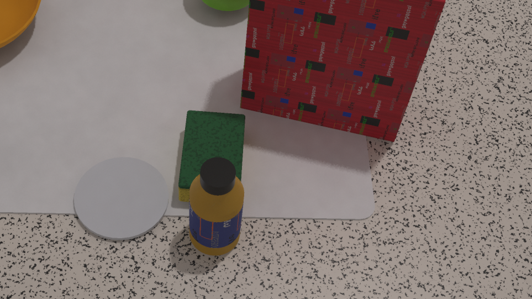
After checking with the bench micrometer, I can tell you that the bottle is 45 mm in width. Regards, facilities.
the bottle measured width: 45 mm
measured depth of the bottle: 661 mm
